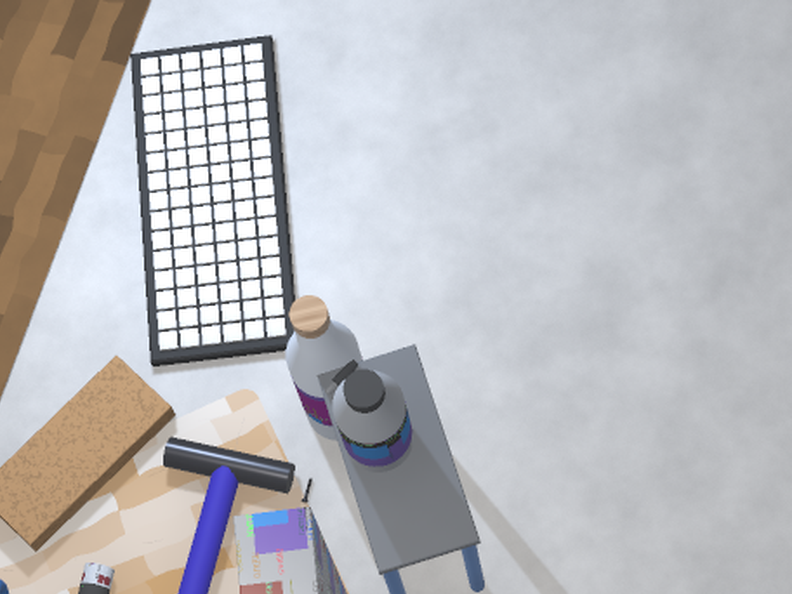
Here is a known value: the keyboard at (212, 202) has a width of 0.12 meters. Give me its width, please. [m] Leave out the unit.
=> 0.12
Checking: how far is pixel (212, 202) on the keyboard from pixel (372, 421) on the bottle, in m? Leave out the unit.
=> 0.4
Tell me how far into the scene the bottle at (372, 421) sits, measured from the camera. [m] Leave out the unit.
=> 1.74
